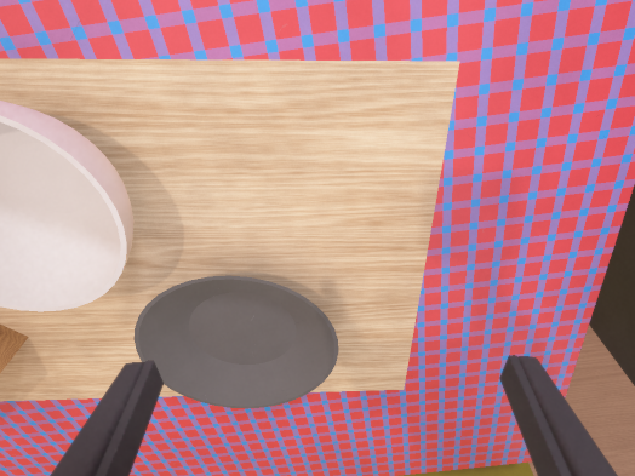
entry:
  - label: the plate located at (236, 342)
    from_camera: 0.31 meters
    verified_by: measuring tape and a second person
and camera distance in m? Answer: Depth: 0.31 meters.
